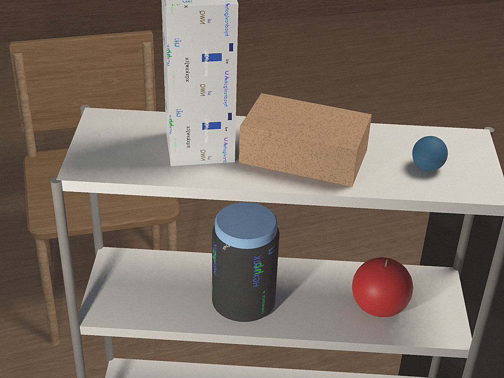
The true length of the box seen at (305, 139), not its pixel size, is 5.9 in.
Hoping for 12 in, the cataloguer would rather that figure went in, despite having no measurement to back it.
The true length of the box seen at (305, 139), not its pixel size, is 5.9 in.
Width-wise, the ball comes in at 1.5 in.
